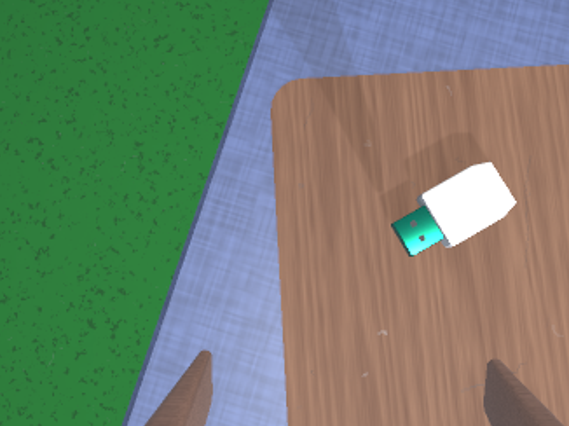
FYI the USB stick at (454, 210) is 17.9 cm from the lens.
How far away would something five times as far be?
89.5 cm
